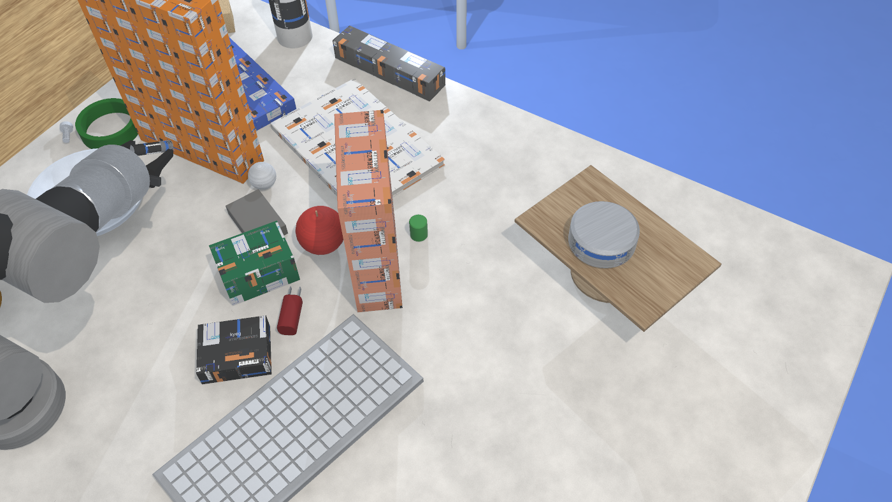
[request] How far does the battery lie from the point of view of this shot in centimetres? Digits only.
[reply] 100.4
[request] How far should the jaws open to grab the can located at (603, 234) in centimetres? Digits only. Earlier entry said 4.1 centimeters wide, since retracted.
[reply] 8.3
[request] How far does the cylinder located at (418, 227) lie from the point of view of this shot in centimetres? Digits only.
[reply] 109.5
